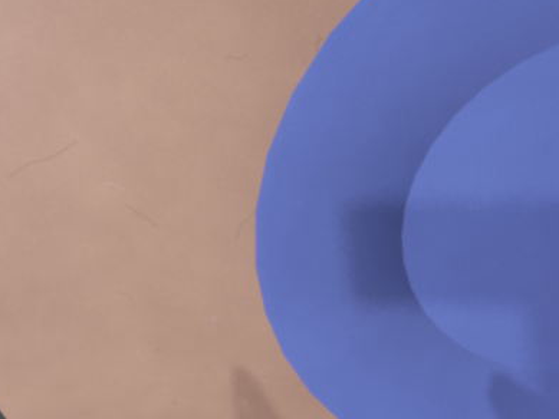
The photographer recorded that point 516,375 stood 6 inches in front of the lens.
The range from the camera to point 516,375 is 6 inches.
